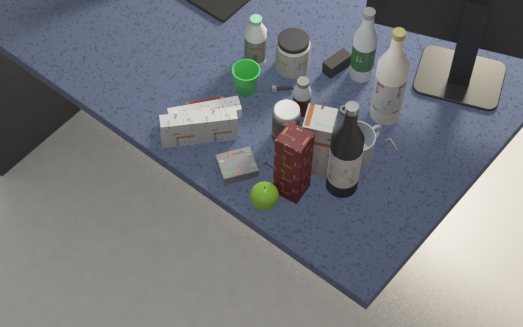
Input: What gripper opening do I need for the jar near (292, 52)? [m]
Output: 0.08 m
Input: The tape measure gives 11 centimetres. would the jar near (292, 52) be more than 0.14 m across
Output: nope
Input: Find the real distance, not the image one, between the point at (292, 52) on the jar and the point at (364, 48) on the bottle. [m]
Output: 0.23 m
